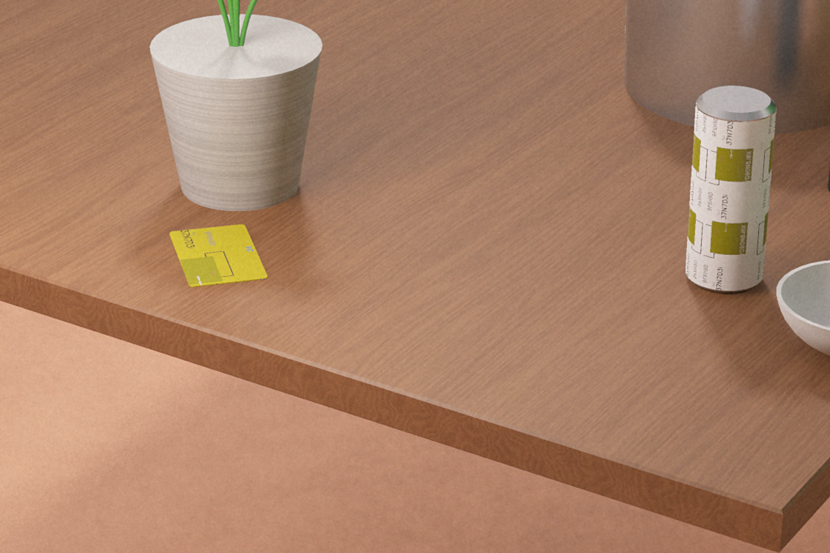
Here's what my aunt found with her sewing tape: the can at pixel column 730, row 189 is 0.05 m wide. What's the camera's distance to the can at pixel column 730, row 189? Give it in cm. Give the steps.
Real size ≈ 5.0 cm (as stated)
Opposite edges: (691, 187), (769, 193)
Size in pixels = √((769 - 691)² + (193 - 187)²) = 78 px
Focal length ≈ 2560 px
Depth = focal length · real size / size in pixels = 2560 · 5.0 / 78 = 164.1 cm
